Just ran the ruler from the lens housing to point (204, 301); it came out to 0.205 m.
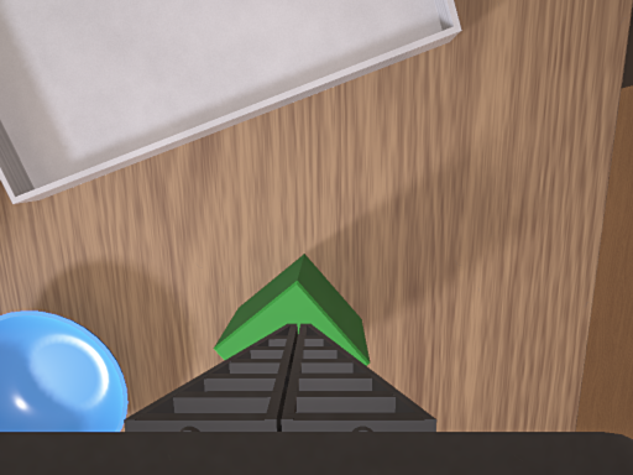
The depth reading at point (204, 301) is 0.205 m.
